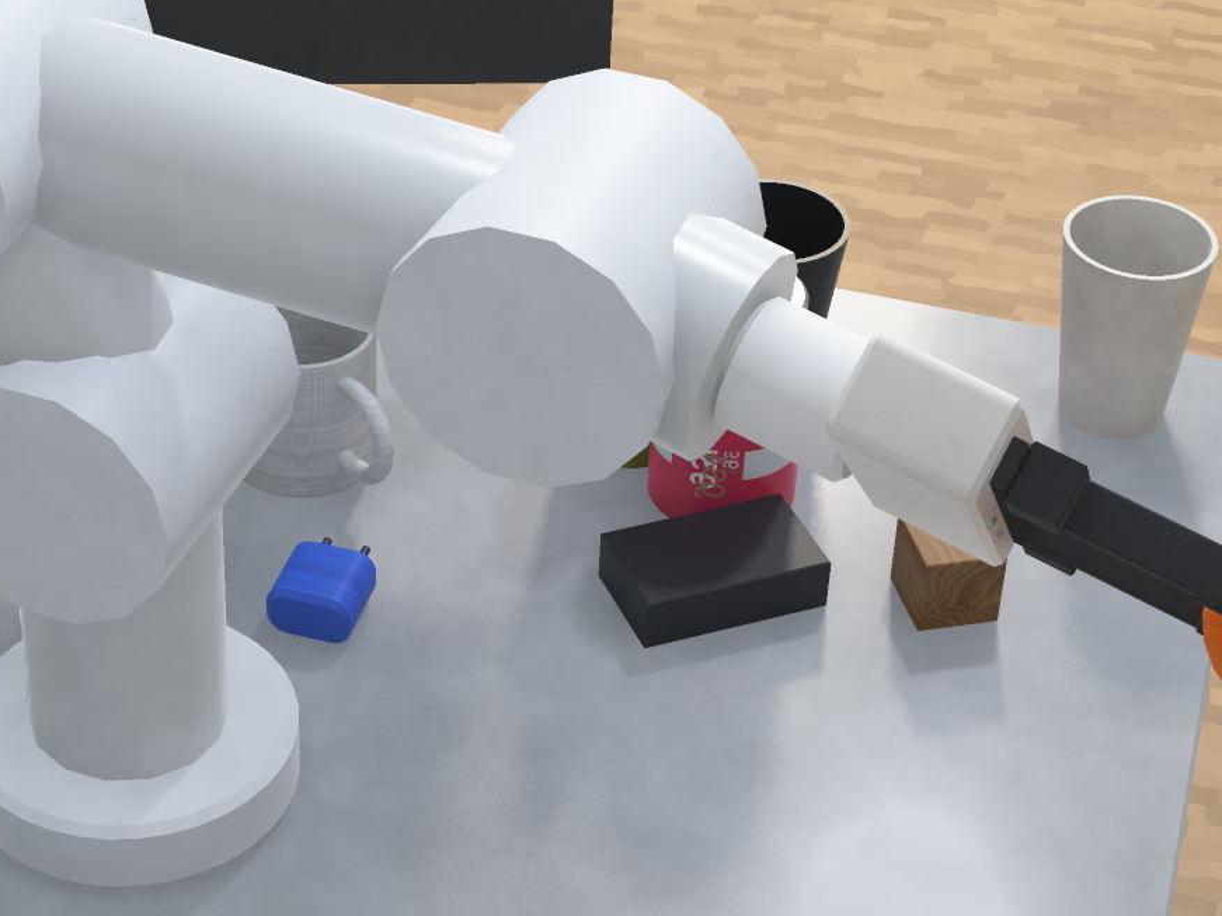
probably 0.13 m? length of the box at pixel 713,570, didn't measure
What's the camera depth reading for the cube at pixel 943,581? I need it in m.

Approx. 1.39 m

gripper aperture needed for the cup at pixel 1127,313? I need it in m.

Approx. 0.06 m

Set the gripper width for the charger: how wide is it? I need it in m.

Approx. 0.04 m

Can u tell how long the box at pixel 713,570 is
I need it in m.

Approx. 0.1 m

